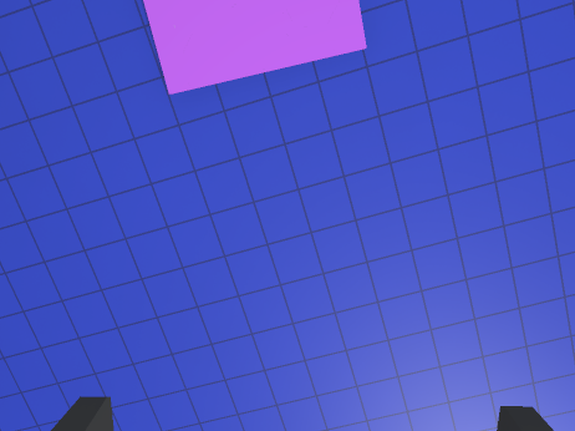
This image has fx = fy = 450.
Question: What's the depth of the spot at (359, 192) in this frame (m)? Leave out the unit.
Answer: 0.173

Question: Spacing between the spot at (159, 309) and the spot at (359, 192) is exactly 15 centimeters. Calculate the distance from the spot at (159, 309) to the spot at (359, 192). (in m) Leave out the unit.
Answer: 0.15

